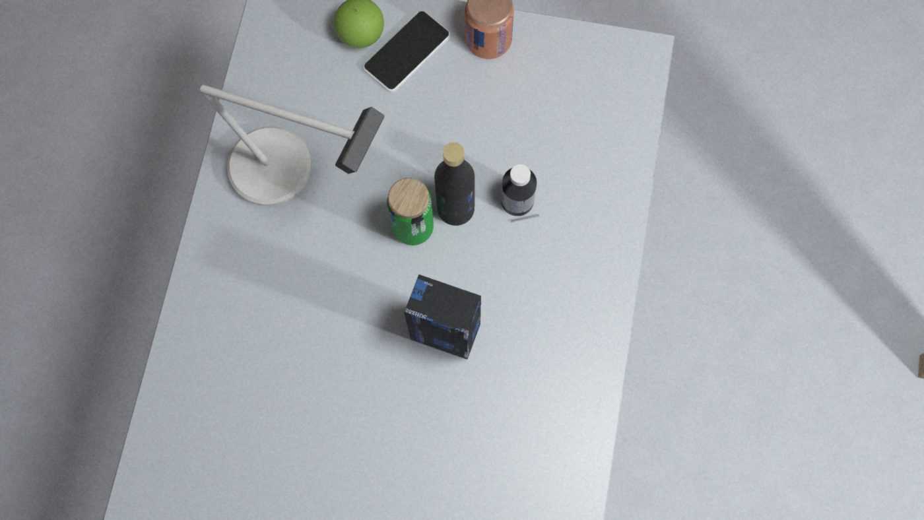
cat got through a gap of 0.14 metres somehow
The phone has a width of 0.07 metres.
